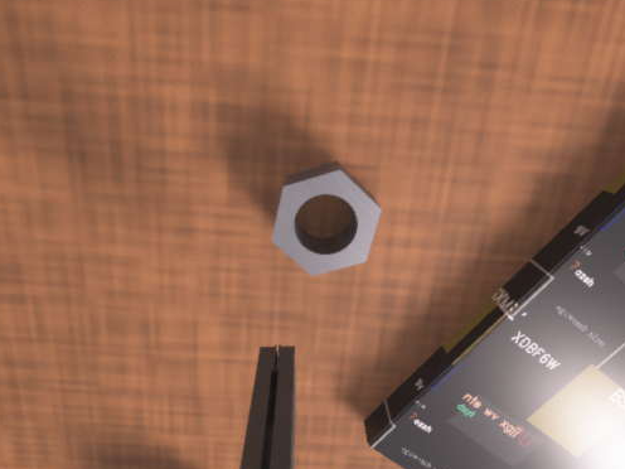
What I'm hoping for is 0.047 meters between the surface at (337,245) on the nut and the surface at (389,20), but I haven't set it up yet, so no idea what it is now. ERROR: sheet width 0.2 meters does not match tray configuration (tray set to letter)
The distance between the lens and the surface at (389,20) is 0.166 meters.
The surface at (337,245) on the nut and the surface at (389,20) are 0.088 meters apart.
